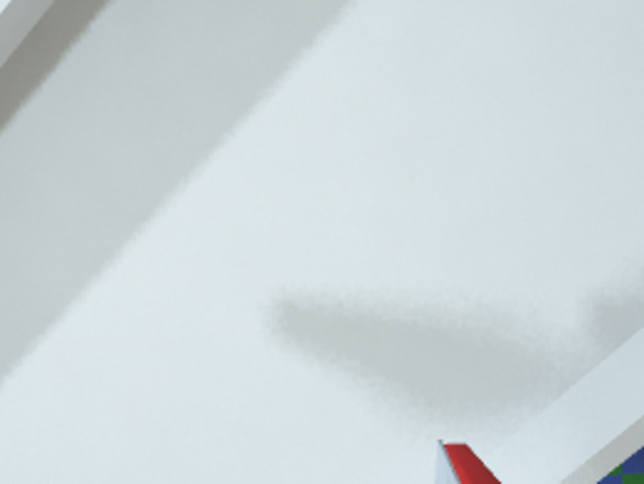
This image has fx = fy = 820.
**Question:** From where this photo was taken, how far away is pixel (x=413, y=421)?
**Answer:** approximately 25 centimetres

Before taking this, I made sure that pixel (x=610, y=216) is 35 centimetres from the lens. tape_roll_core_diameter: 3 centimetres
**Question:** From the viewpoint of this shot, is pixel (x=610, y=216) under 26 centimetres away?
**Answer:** no

